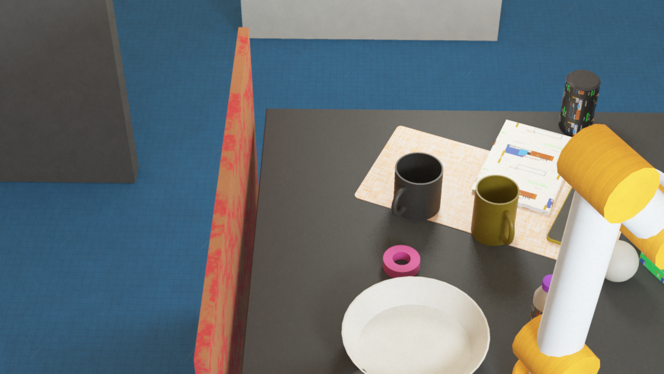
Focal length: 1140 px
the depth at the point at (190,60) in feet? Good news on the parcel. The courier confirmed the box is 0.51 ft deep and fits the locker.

11.4 ft

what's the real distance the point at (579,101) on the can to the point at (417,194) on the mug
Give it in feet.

1.3 ft

